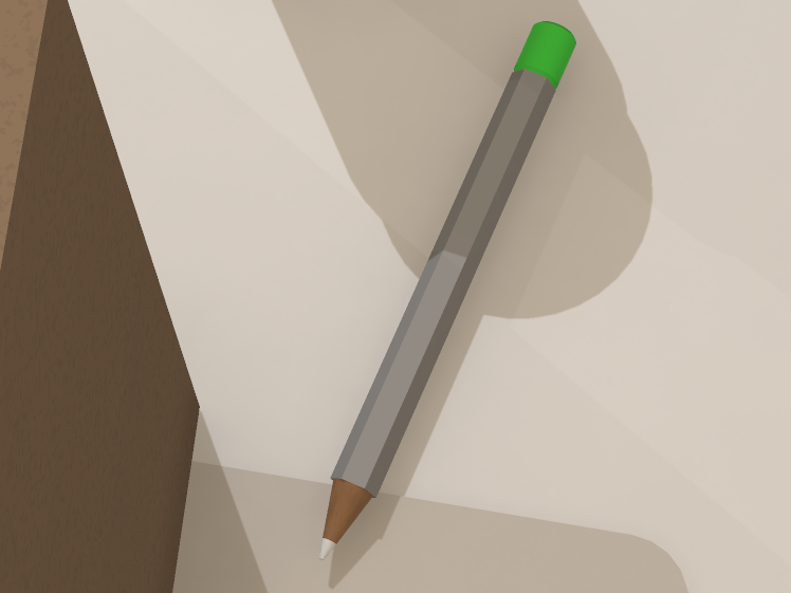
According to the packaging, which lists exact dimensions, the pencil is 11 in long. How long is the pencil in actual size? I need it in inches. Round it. 11 in.
